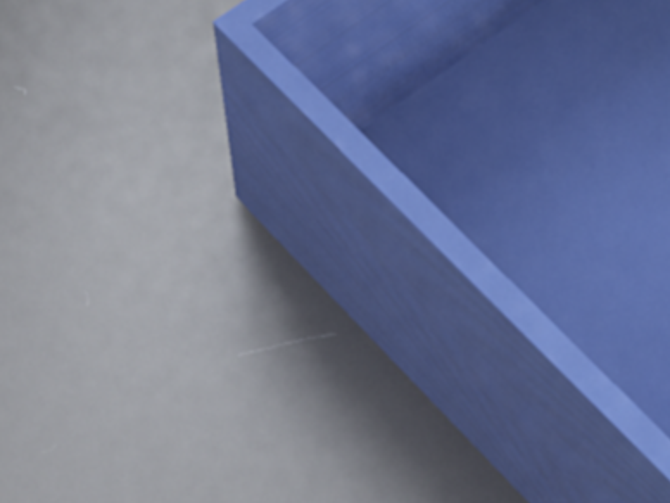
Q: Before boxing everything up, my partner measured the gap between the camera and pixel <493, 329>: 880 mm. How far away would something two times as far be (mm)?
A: 1760 mm
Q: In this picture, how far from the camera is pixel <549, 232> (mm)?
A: Approximately 1015 mm
